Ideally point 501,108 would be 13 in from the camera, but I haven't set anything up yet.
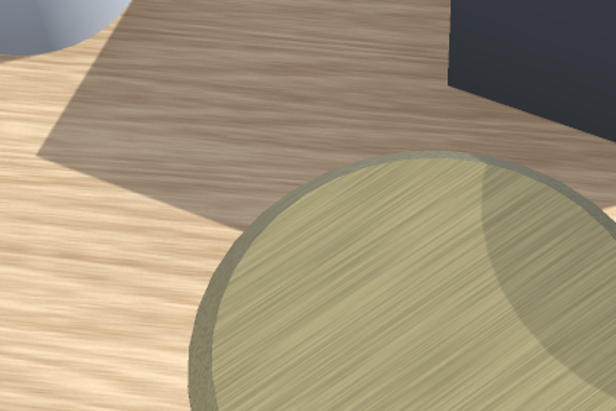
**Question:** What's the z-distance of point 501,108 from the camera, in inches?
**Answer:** about 15.2 in

